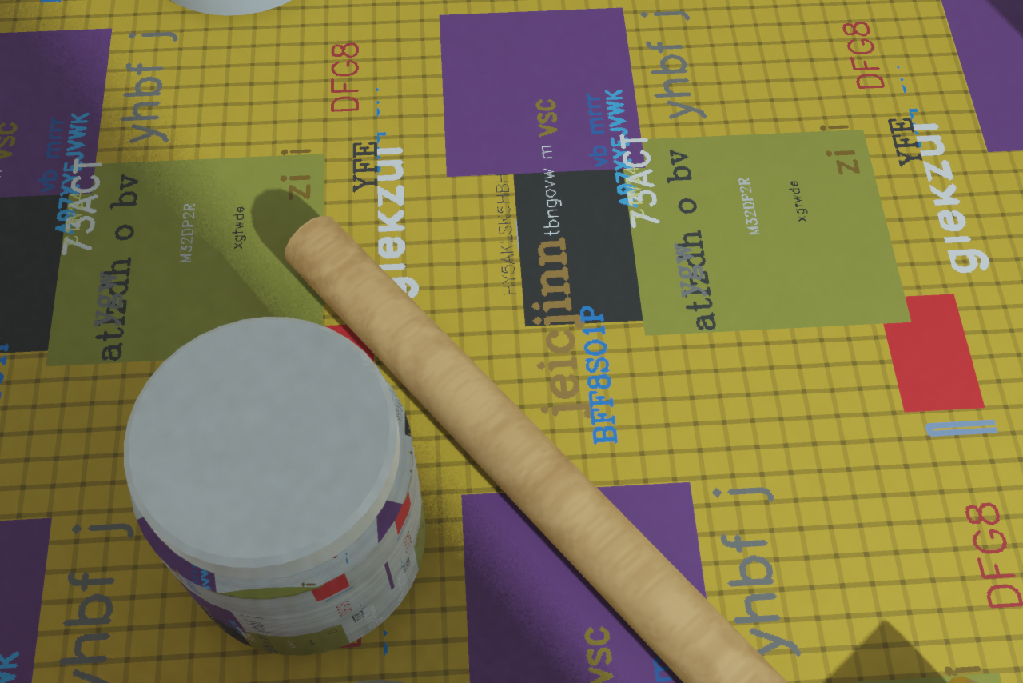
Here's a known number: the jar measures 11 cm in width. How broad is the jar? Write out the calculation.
True size = 11.0 cm (as stated)
So the width is 11.0 cm.
